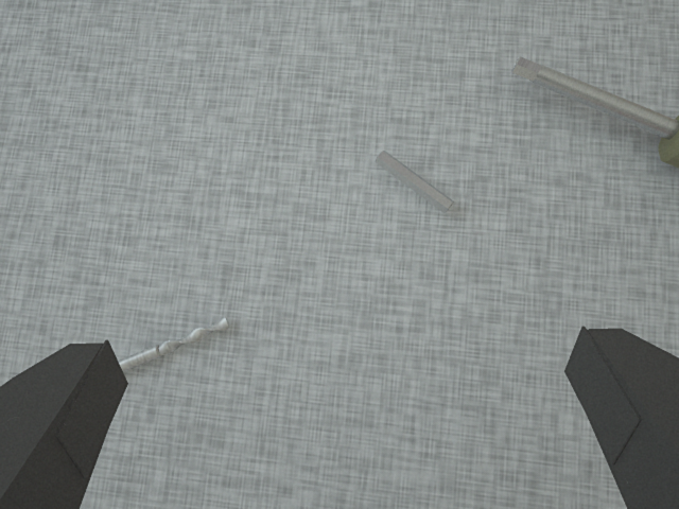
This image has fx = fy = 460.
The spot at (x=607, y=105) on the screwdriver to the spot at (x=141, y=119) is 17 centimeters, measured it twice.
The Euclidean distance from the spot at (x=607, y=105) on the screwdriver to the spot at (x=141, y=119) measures 17 centimeters.
